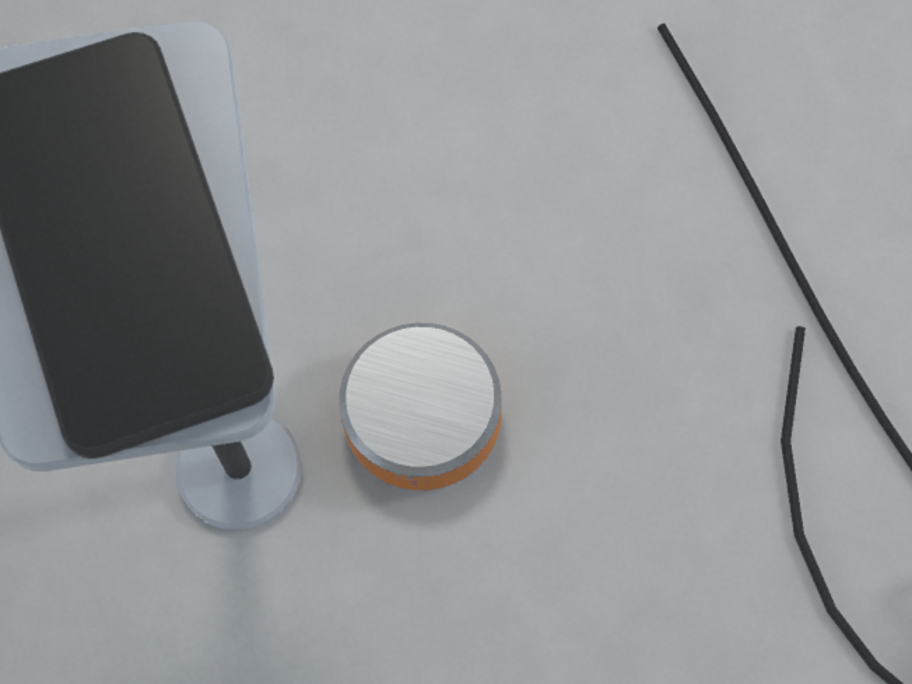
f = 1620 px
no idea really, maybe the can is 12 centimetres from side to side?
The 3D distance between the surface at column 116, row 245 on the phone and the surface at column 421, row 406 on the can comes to 29.3 centimetres.
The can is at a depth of 84.1 centimetres.
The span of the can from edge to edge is 8.3 centimetres.
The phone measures 7.3 centimetres across.
